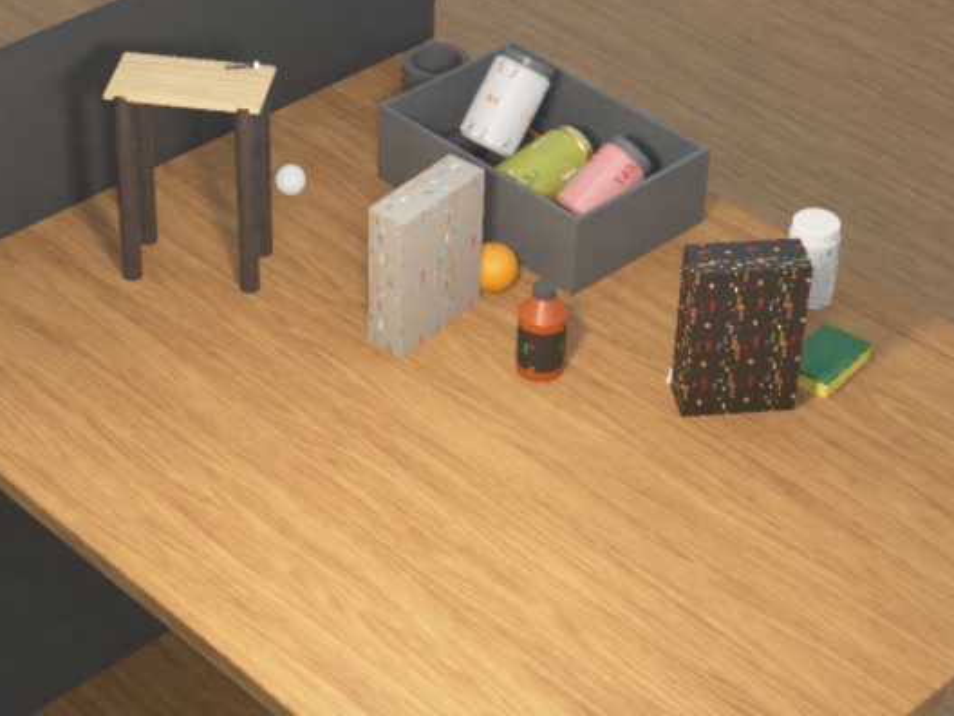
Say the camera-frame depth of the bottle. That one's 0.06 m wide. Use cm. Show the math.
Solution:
Physical span ≈ 6.0 cm (from the question)
Opposite edges: (517, 329), (565, 332)
Span in pixels = √((565 − 517)² + (332 − 329)²) = 48 px
Focal length ≈ 2480 px
Distance from the camera = focal length × physical span / span in pixels = 2480 × 6.0 / 48 = 310.0 cm
